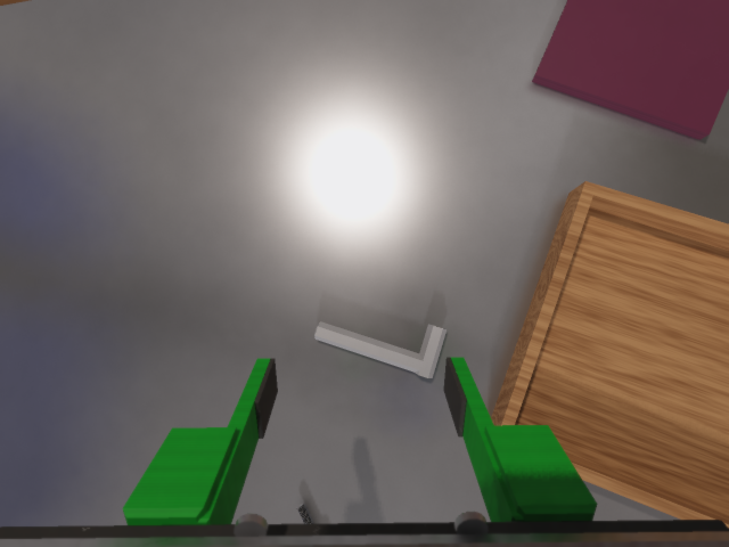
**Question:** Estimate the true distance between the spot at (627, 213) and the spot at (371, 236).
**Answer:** 12.7 centimetres

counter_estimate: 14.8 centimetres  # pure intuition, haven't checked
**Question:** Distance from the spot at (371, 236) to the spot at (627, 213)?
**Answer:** 12.7 centimetres

